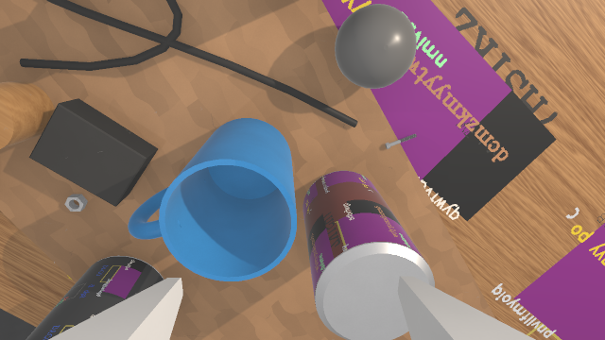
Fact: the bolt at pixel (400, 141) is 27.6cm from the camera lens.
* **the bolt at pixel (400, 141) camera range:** 27.6cm
